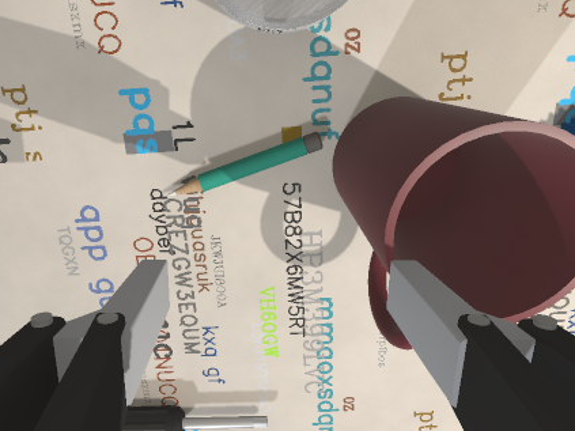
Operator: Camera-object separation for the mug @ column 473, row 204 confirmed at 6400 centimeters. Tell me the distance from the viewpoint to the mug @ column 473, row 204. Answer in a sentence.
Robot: I think there's been a mix-up: it looks like 22.9 centimeters, not 6400 centimeters.
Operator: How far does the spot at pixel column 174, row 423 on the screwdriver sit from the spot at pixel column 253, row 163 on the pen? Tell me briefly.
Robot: approx 18.4 centimeters
